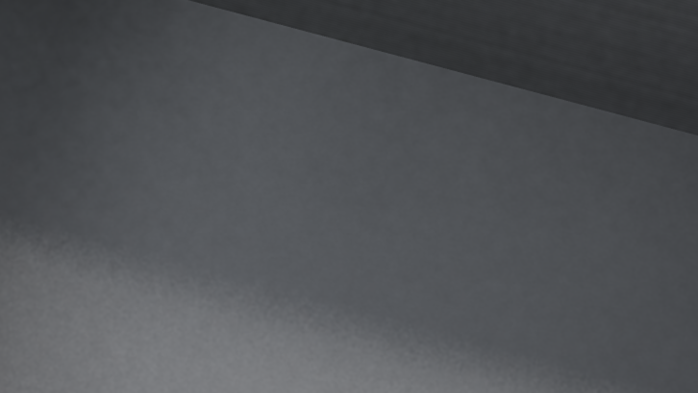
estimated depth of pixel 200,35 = 0.46 m
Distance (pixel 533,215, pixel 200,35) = 0.07 m
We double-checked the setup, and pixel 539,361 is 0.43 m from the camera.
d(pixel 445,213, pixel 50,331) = 0.07 m
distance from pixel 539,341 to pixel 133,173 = 0.07 m
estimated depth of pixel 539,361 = 0.43 m
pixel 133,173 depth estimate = 0.44 m
